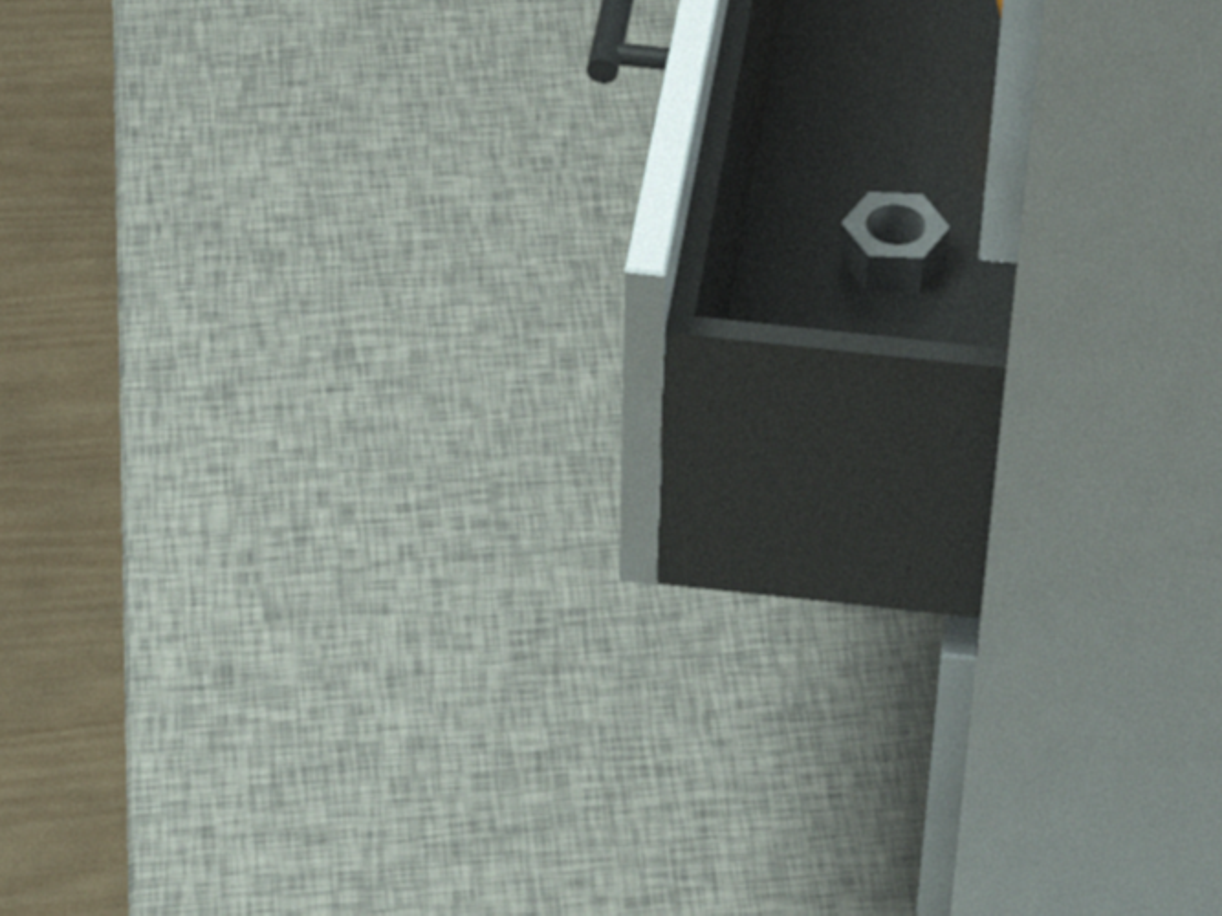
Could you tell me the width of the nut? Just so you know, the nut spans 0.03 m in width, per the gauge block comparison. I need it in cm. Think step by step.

Actual size: about 3.0 cm, as given
Answer: 3.0 cm
